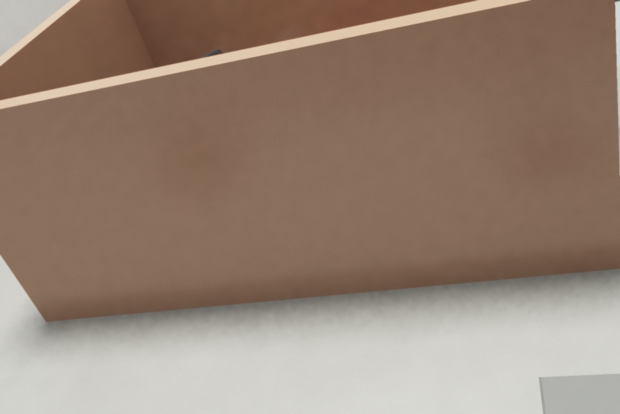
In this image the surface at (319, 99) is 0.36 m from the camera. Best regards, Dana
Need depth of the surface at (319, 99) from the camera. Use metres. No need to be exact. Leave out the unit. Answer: 0.36
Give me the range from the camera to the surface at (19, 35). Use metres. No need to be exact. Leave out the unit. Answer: 3.04
